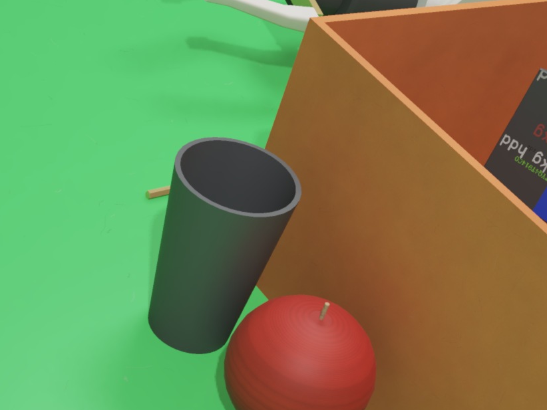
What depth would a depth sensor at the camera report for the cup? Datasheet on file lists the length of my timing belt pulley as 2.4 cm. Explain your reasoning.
Physical span ≈ 12.1 cm
Opposite edges: (157, 337), (254, 144)
Apparent span = sqrt((254 - 157)^2 + (337 - 144)^2) = 216 px
Focal length ≈ 1280 px
Distance from the camera = focal length * physical span / apparent span = 1280 * 12.1 / 216 = 71.7 cm
